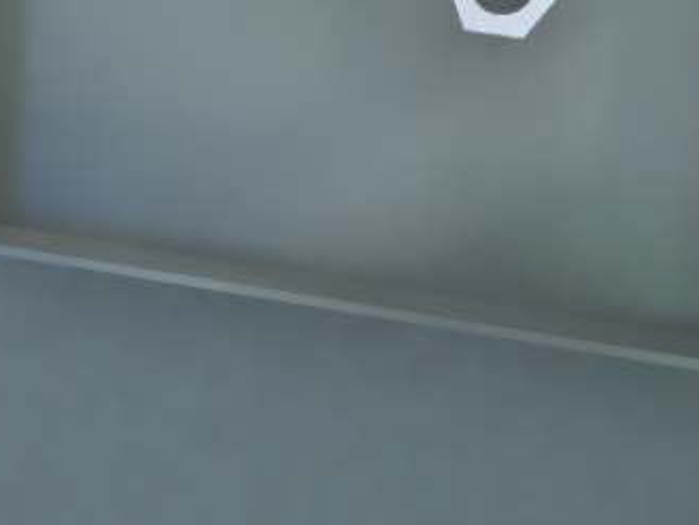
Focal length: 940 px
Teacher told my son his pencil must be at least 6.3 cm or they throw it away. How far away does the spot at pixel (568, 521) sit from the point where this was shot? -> 21.2 cm.
